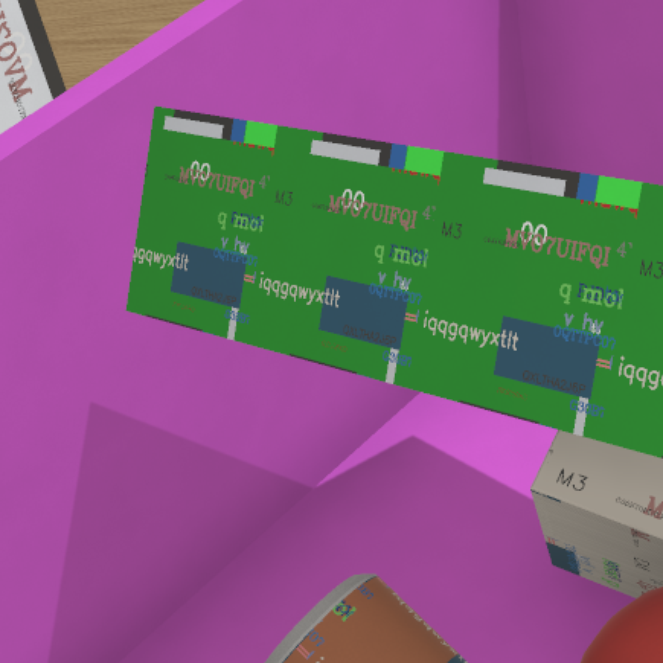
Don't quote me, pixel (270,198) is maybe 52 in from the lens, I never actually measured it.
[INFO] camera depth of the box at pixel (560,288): 17.3 in.
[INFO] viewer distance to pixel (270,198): 20.2 in.
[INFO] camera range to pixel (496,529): 28 in.
